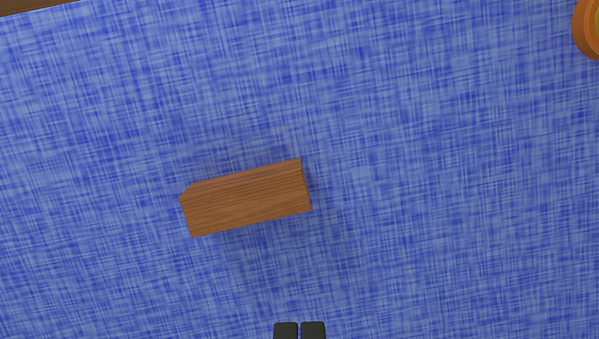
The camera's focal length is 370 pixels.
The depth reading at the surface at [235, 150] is 42.4 centimetres.
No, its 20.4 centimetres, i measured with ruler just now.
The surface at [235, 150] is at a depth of 20.4 centimetres.
